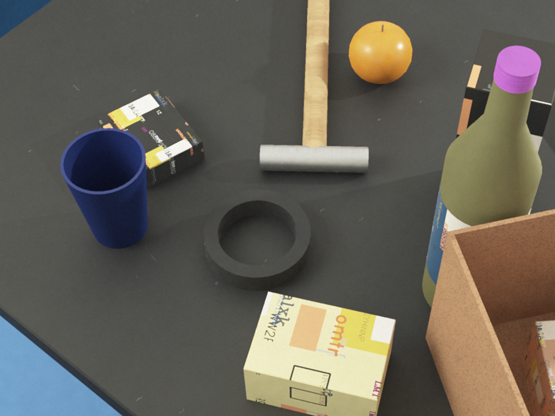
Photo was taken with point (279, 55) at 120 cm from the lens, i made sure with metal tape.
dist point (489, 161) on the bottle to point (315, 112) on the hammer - 34 cm
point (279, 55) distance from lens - 120 cm
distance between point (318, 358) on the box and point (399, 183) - 27 cm
